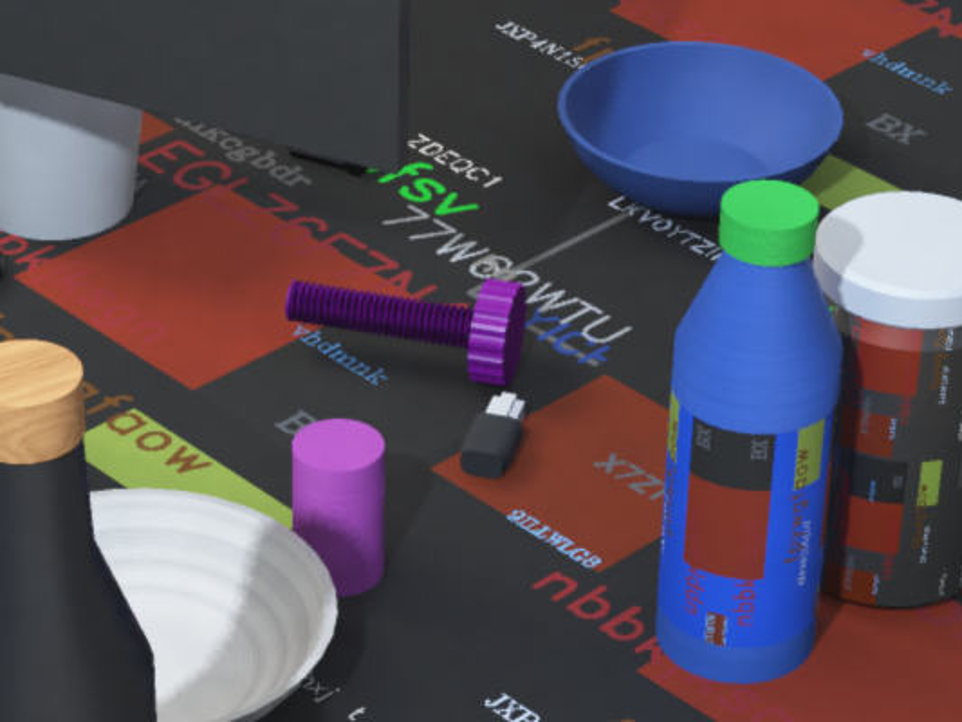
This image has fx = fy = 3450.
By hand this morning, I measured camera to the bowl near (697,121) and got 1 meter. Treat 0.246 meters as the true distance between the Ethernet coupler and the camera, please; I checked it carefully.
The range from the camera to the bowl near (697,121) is 1 meter.
